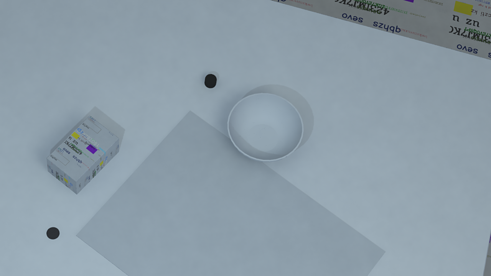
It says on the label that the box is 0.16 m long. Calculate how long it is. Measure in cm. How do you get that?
True size = 16.0 cm (given)
Answer: 16.0 cm
